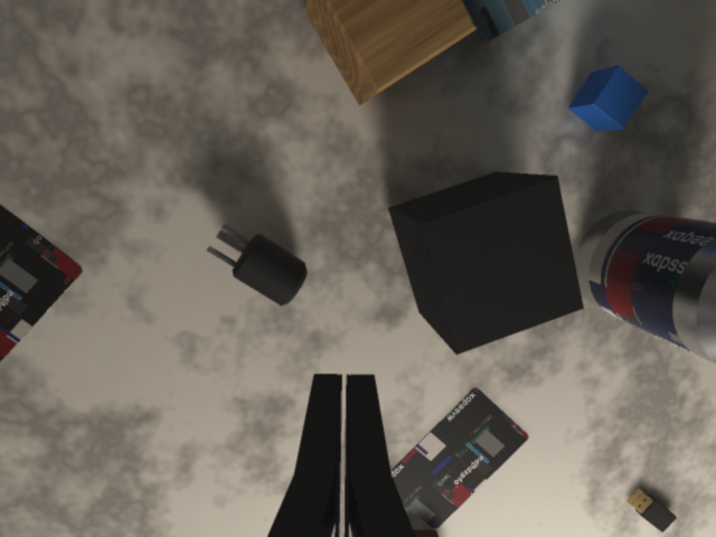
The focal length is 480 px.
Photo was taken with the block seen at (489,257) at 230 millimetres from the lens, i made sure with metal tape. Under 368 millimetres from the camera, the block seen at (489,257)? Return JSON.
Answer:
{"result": true}
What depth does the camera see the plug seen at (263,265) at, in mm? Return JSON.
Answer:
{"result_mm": 248}
